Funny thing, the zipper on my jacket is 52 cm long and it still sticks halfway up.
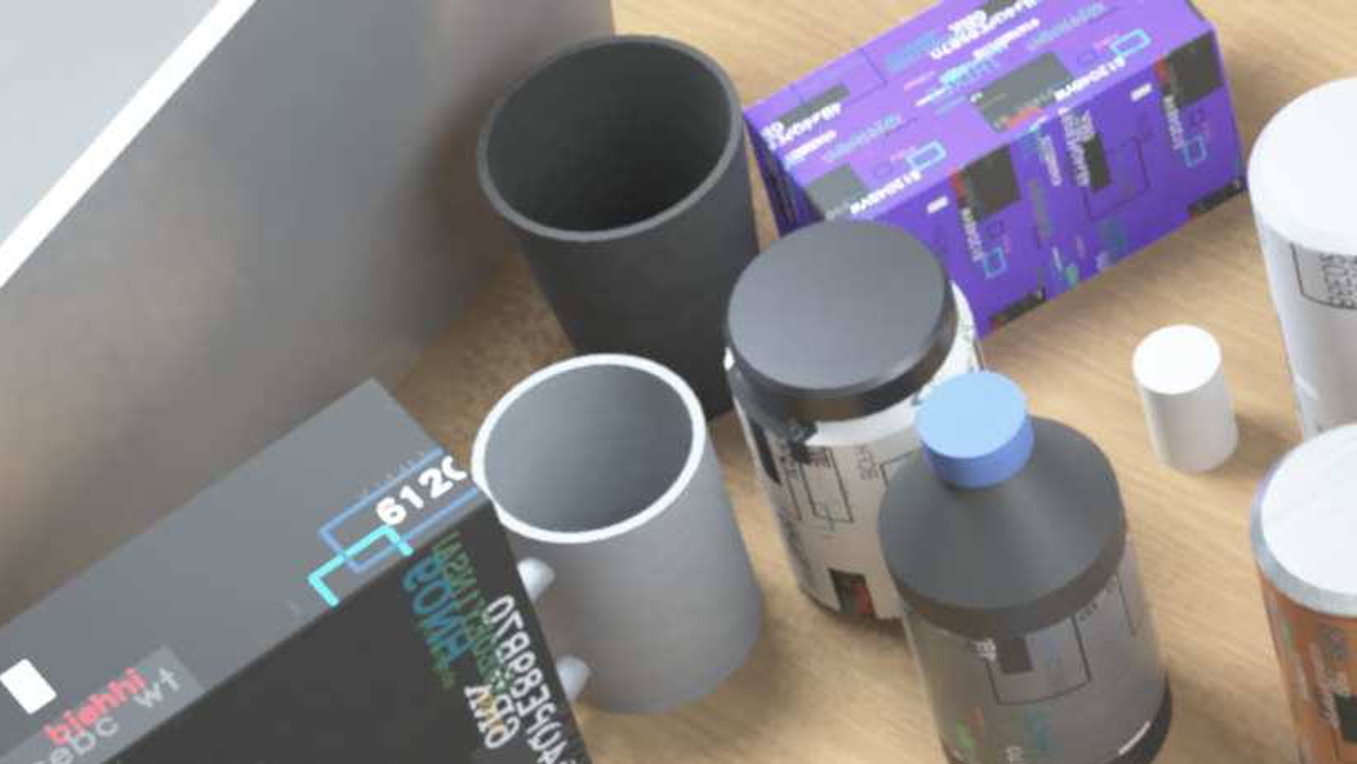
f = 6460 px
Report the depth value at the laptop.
Approximately 181 cm

